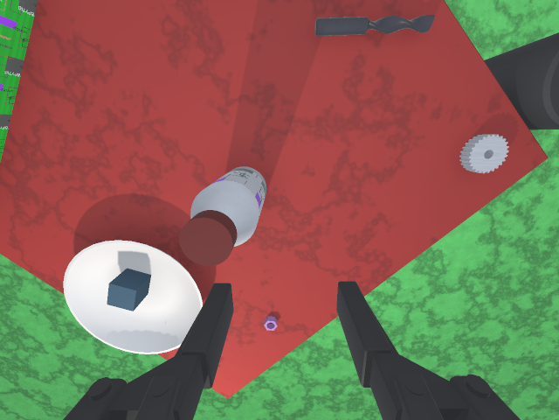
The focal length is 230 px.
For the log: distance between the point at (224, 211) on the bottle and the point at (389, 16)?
About 22.1 cm
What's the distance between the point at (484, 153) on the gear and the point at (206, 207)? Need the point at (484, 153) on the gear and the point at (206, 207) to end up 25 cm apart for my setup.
About 27.1 cm
